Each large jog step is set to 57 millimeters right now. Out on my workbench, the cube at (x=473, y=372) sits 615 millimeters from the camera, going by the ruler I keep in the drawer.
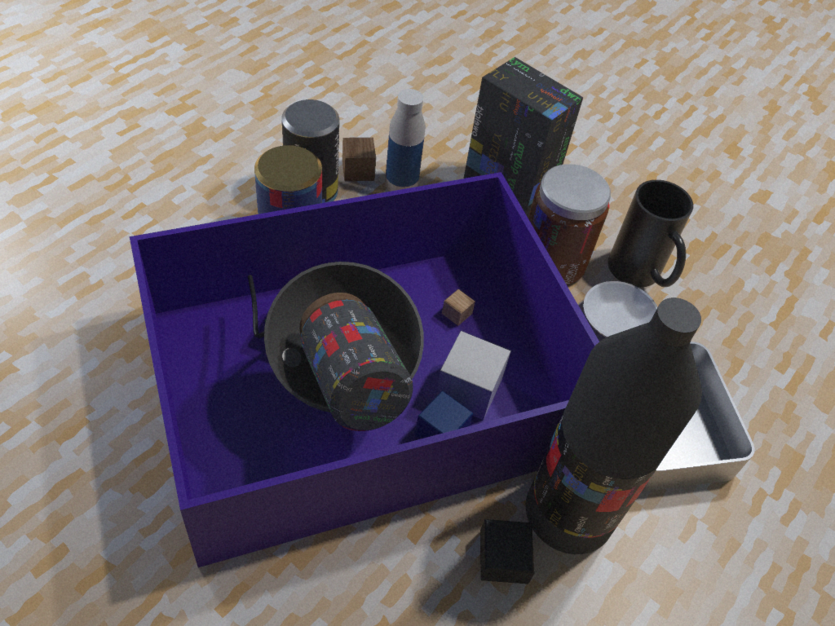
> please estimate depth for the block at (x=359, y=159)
773 millimeters
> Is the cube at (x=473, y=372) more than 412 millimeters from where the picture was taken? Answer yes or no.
yes
